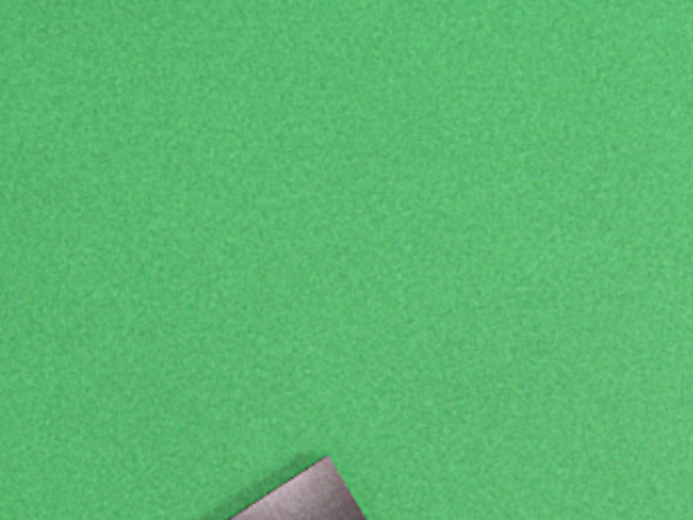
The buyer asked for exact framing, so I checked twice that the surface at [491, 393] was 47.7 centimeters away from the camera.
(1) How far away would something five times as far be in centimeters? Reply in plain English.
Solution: It works out to 238.5 centimeters.
